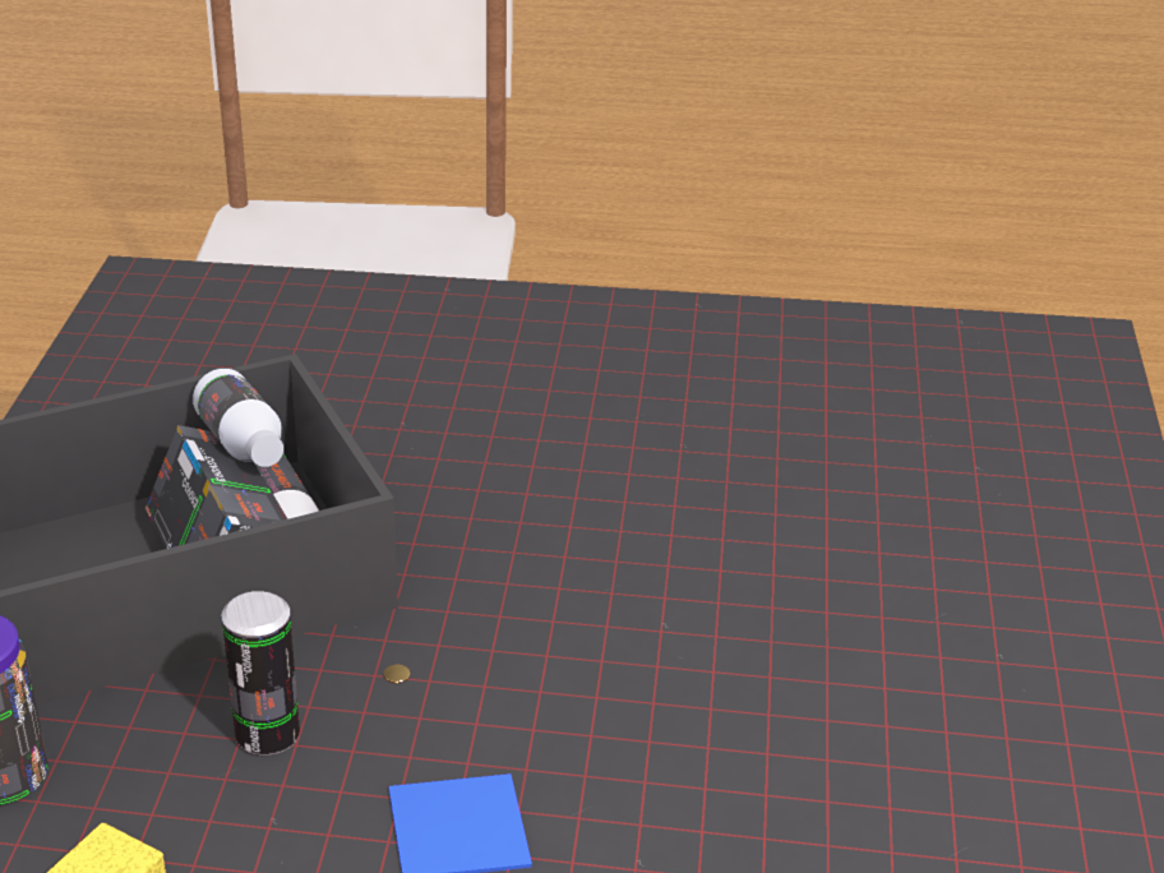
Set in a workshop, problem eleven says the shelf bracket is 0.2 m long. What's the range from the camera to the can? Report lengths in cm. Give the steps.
True size: about 5.1 cm
Opposite edges: (229, 676), (294, 670)
Apparent size = sqrt((294 - 229)^2 + (676 - 670)^2) = 65 px
Focal length: about 1810 px
Distance = focal length * true size / apparent size = 1810 * 5.1 / 65 = 142.0 cm
